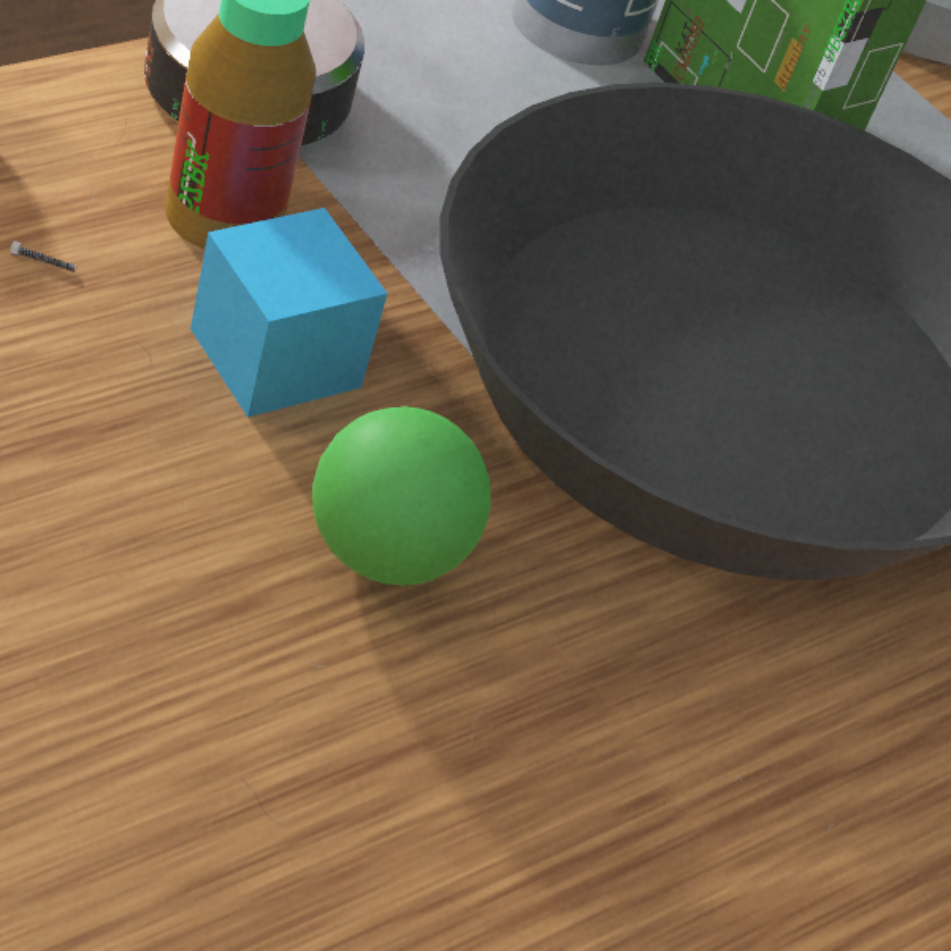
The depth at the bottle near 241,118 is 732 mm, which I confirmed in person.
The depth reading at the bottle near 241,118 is 732 mm.
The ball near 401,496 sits 639 mm from the camera.
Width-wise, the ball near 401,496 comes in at 58 mm.
